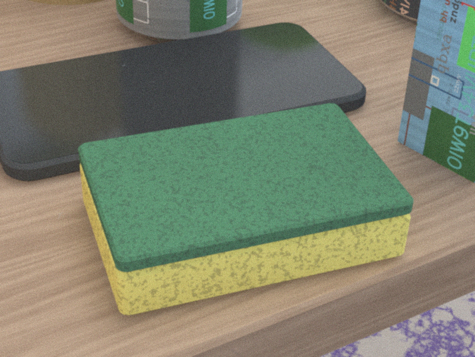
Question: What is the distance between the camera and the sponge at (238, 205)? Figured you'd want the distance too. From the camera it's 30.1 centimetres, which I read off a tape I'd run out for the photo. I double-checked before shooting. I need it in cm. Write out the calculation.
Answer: Distance: about 30.1 cm (as stated)
There's nothing to calculate: the depth is 30.1 cm.
